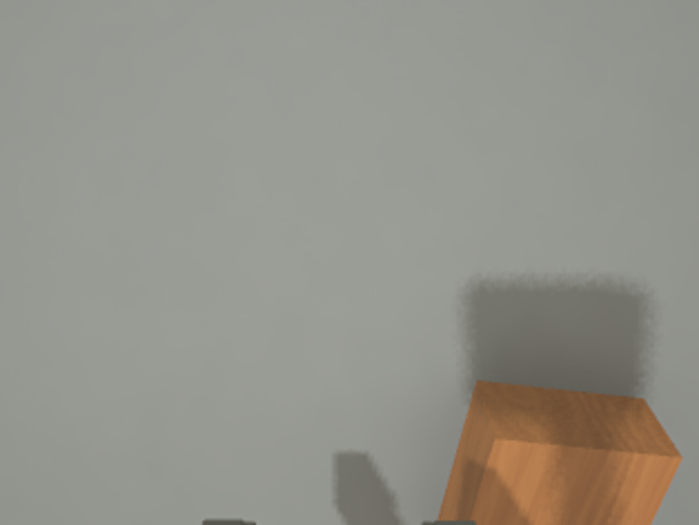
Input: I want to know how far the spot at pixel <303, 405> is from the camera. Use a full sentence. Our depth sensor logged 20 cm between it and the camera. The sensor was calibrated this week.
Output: The depth of the spot at pixel <303, 405> is 20 cm.
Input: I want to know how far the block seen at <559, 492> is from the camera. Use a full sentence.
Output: In camera coordinates, the block seen at <559, 492> has a depth of 18.4 cm.
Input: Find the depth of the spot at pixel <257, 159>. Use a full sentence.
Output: The camera sees the spot at pixel <257, 159> at a depth of 16.8 cm.
